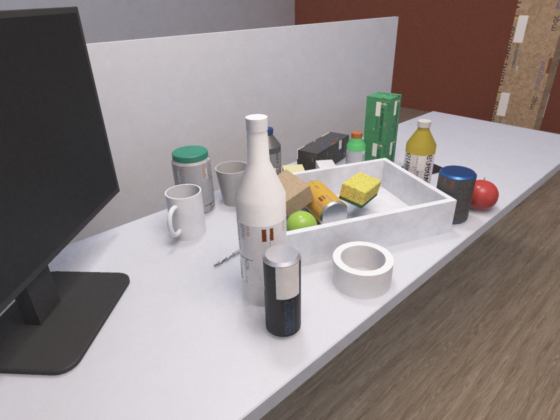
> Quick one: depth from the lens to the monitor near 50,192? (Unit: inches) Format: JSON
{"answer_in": 24.4}
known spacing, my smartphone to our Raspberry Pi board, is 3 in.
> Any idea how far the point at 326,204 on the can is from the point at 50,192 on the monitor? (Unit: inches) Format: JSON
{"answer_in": 19.5}
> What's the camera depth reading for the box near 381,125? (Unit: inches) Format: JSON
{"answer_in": 42.9}
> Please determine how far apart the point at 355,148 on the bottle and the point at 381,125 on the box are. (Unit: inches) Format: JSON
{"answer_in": 3.7}
